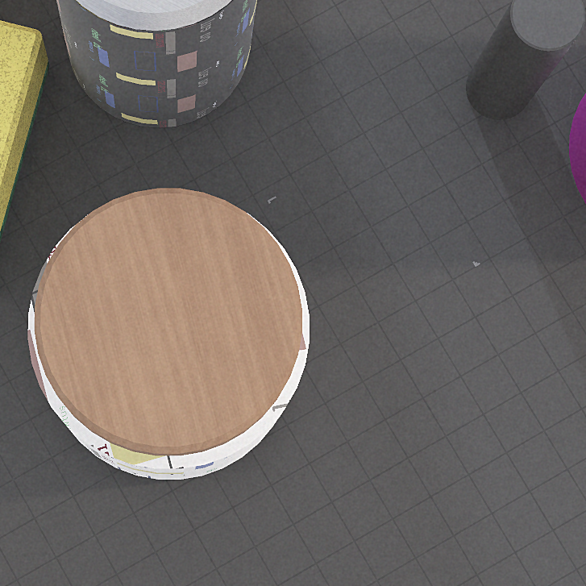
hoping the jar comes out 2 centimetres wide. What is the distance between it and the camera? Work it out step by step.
Real size ≈ 8.6 cm
Opposite edges: (62, 420), (278, 242)
Size in the image = √((278 - 62)² + (420 - 242)²) = 280 px
Focal length ≈ 1710 px
Depth = focal length × real size / size in the image = 1710 × 8.6 / 280 = 52.5 cm
